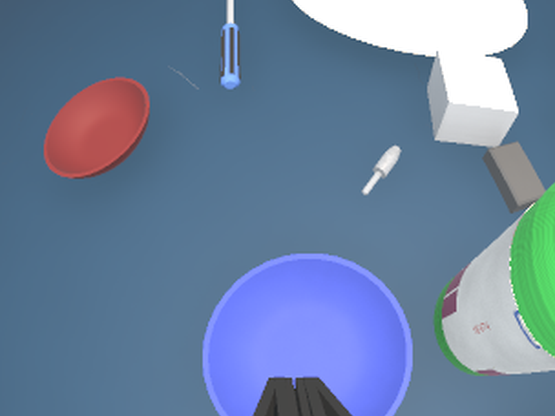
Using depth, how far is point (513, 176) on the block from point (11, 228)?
About 36.7 cm.
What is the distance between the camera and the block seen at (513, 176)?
About 20.6 cm.
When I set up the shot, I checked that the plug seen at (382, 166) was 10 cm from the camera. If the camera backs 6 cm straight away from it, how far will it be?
16 cm.
